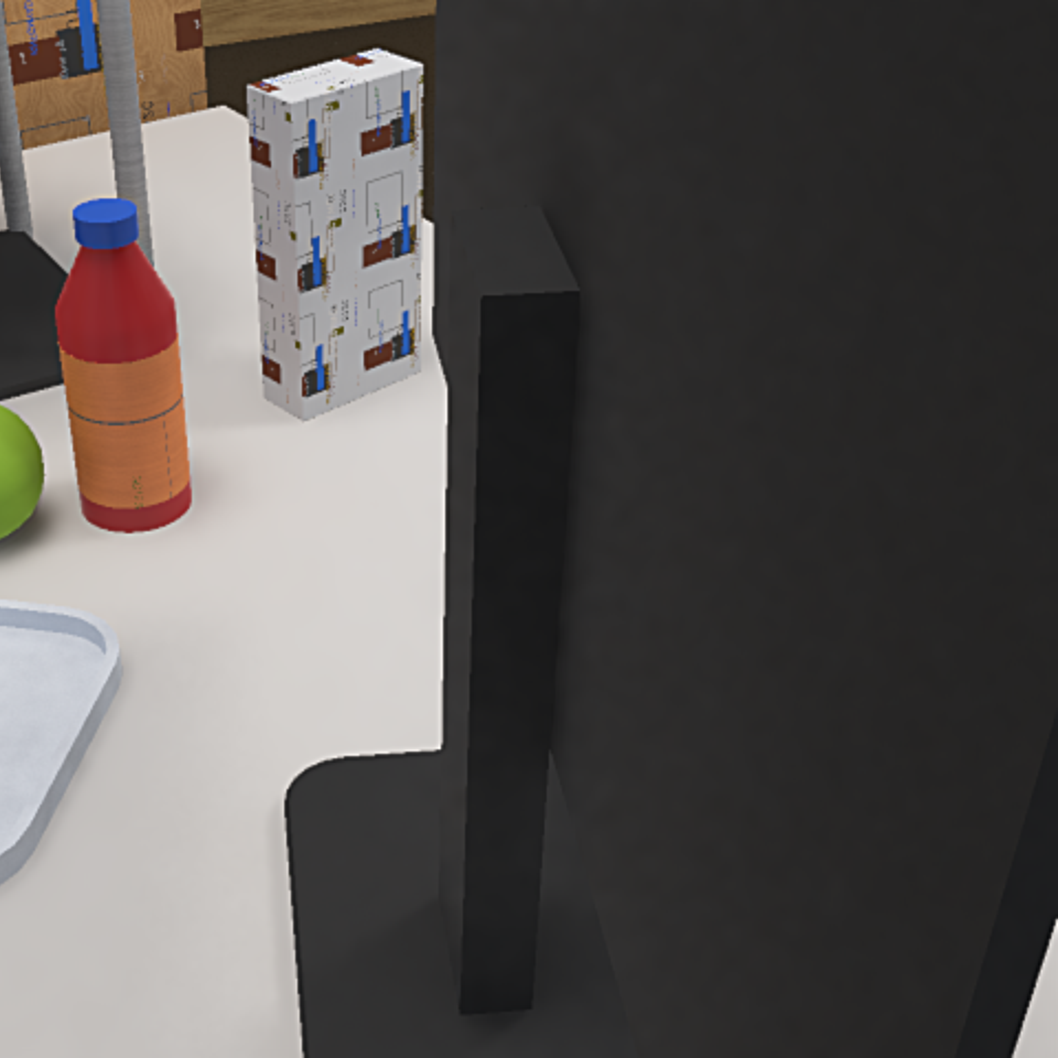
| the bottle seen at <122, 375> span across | 5.6 centimeters. |
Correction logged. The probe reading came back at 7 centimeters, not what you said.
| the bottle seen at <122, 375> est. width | 7 centimeters. |
